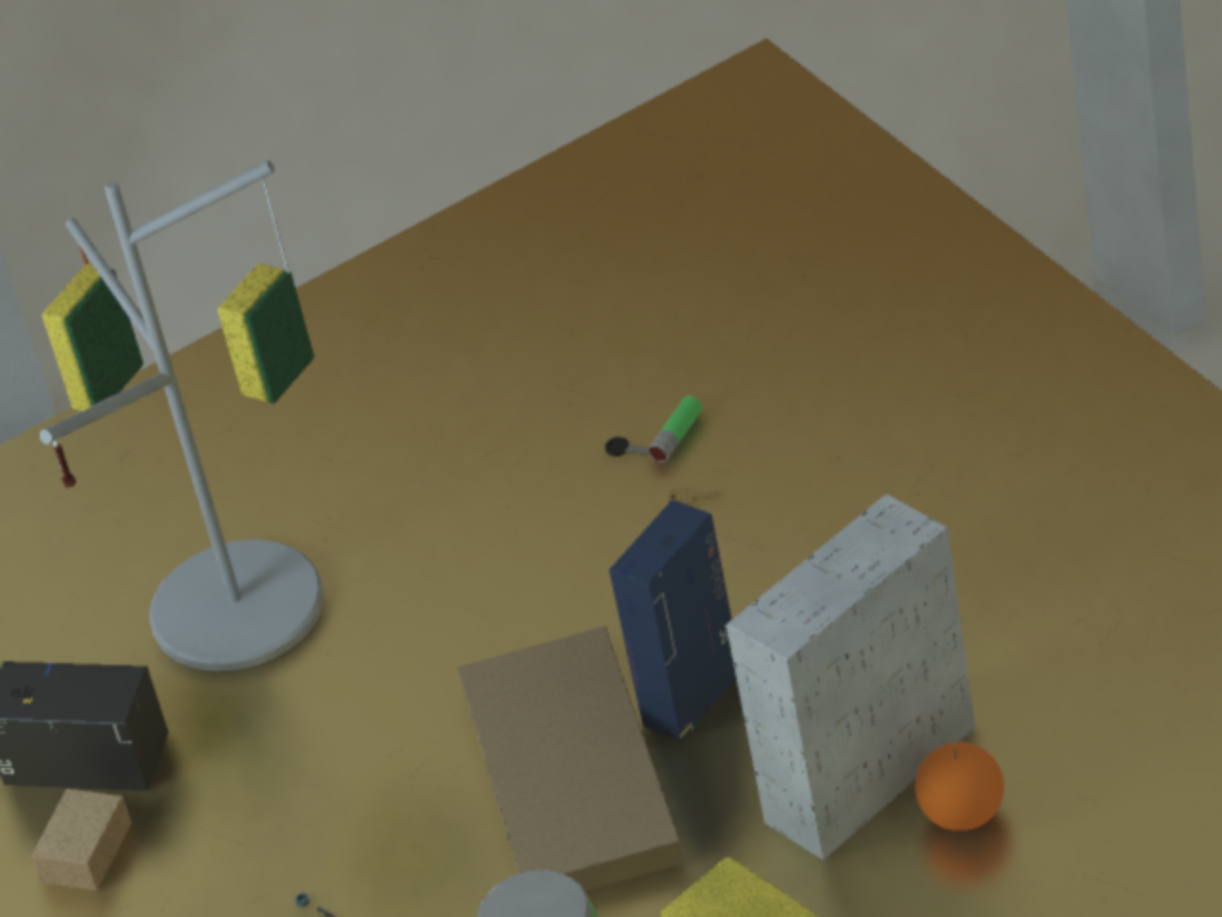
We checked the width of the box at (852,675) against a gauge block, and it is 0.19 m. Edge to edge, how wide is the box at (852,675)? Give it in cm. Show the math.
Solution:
True size ≈ 19.0 cm (your figure)
No estimate is needed, so the answer is 19.0 cm.
